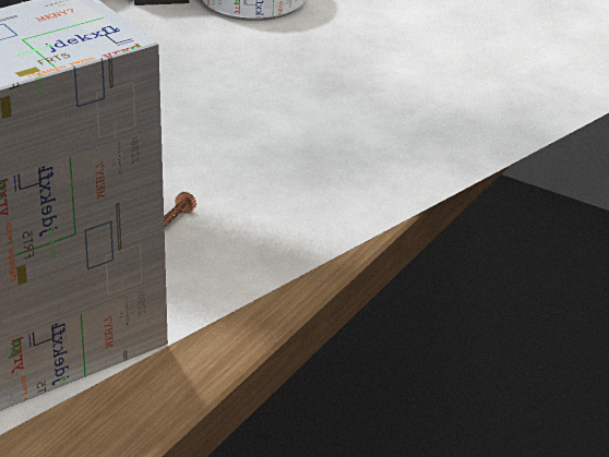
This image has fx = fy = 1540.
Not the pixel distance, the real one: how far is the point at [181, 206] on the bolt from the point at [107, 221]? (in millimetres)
151 mm
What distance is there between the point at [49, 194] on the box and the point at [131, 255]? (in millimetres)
60 mm
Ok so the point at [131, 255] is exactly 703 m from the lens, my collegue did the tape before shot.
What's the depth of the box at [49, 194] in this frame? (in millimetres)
658 mm
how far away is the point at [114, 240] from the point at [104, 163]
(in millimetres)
42 mm
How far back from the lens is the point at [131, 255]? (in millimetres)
Roughly 703 mm. The 703 m figure must have the wrong number or unit.
